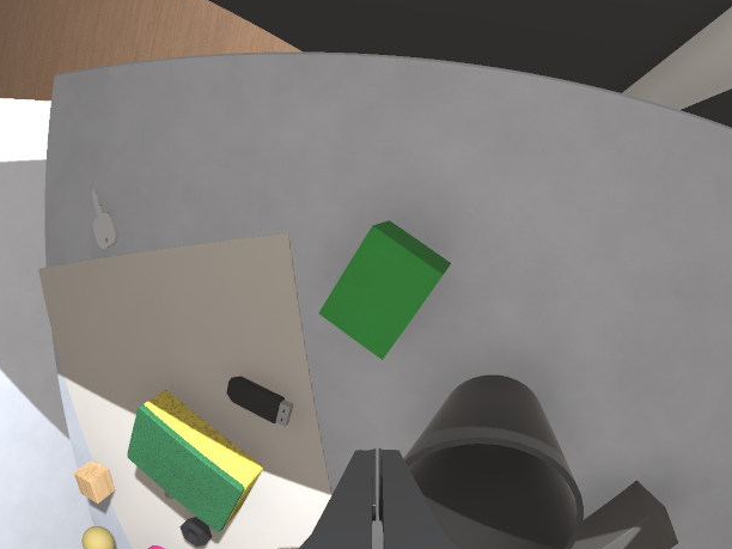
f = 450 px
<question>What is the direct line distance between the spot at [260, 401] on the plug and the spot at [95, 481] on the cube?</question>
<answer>25.5 centimeters</answer>
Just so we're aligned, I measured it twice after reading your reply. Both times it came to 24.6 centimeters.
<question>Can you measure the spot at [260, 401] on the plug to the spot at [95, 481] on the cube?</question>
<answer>24.6 centimeters</answer>
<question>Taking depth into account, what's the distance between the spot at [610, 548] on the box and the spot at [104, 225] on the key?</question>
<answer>40.8 centimeters</answer>
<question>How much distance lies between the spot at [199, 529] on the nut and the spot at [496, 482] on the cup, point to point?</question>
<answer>26.8 centimeters</answer>
